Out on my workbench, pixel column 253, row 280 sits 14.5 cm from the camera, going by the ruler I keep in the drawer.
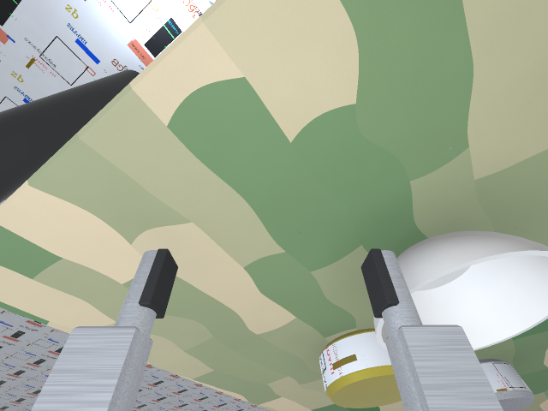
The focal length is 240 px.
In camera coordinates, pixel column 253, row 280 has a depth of 14.5 cm.
